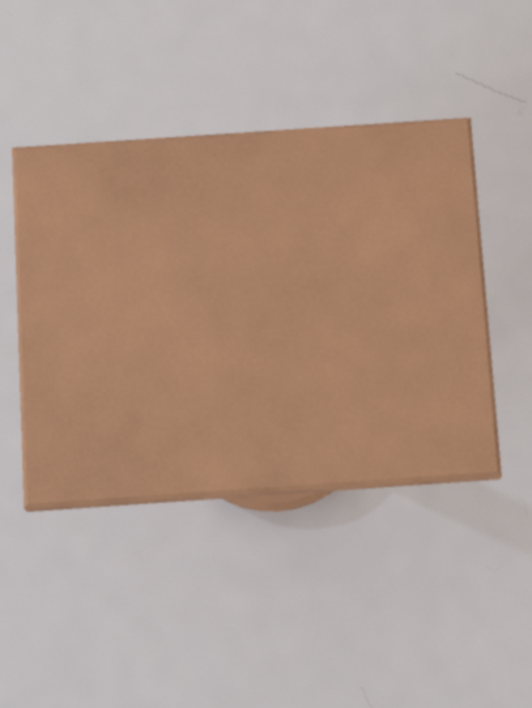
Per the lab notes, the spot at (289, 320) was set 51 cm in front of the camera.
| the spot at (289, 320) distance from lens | 51 cm |
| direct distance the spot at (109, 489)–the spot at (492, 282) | 20 cm |
